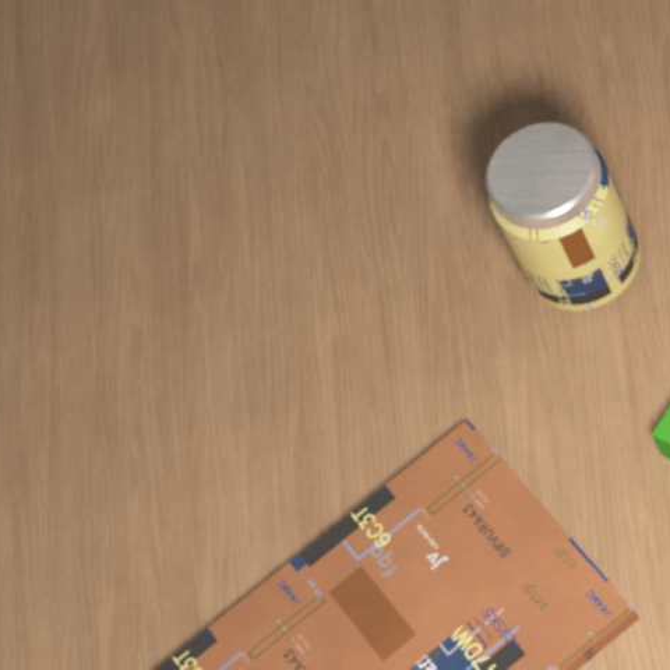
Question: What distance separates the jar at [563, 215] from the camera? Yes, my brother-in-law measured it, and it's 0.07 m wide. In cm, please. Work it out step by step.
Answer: Physical size ≈ 7.0 cm, as given
Endpoints: (508, 243), (616, 189)
Size in pixels = √((616 - 508)² + (243 - 189)²) = 121 px
Focal length ≈ 2510 px
Distance from the camera = focal length × physical size / size in pixels = 2510 × 7.0 / 121 = 145.2 cm
